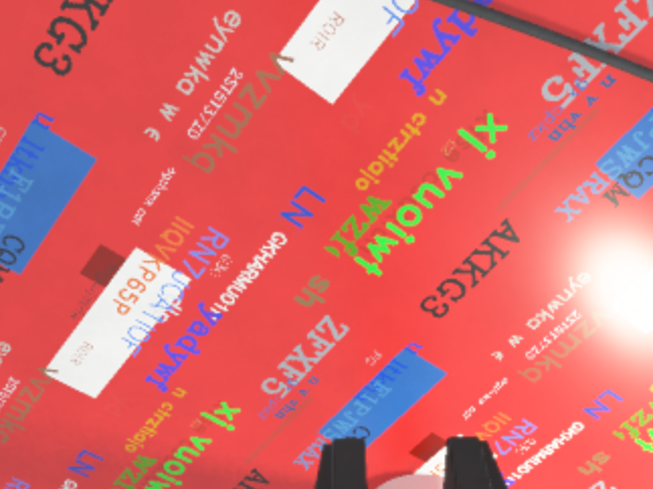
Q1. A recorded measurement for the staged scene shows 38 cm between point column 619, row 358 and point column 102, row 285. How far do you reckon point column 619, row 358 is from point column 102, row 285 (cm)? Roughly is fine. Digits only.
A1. 38

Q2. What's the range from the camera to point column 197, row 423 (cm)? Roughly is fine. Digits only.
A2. 54

